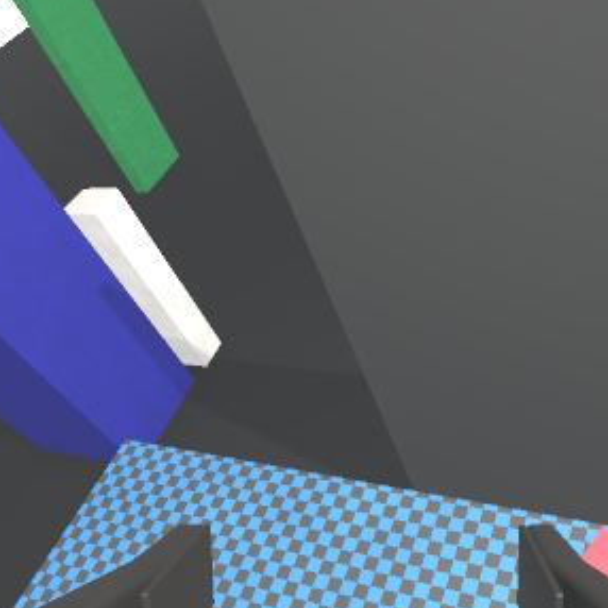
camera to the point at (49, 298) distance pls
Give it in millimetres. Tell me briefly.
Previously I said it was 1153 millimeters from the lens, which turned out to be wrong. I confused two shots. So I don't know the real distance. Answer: Somewhere near 1466 millimeters.
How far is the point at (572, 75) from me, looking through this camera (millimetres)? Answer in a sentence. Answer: The depth is 528 millimeters.
